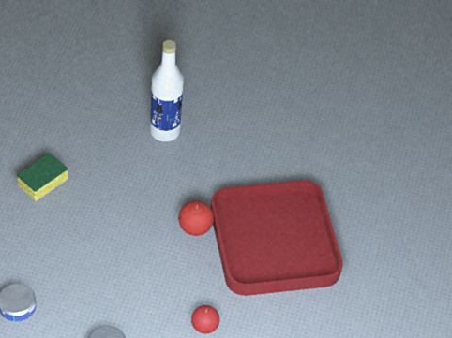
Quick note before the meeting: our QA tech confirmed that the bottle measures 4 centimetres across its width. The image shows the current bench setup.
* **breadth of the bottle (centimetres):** 4
